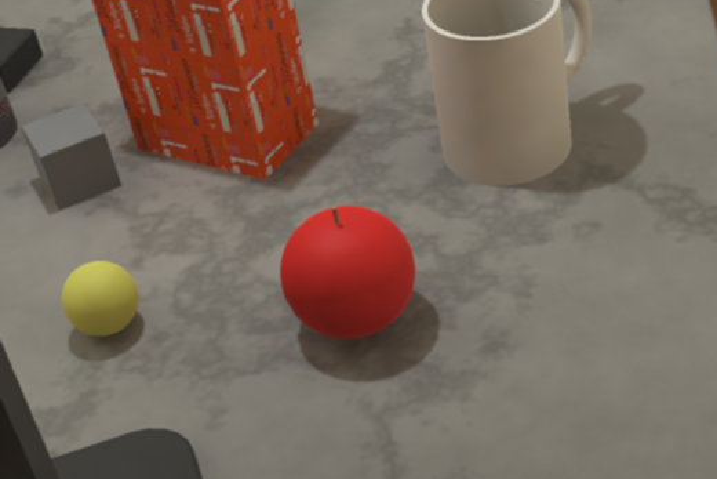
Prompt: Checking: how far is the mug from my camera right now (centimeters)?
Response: ~80.2 cm

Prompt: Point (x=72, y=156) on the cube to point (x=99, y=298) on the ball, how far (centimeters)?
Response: ~13.8 cm

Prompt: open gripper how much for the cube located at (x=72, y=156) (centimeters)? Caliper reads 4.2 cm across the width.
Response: 4.2 cm

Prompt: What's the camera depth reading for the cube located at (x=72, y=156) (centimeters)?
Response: ~86.5 cm

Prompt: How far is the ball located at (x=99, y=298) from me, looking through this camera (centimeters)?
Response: ~76 cm

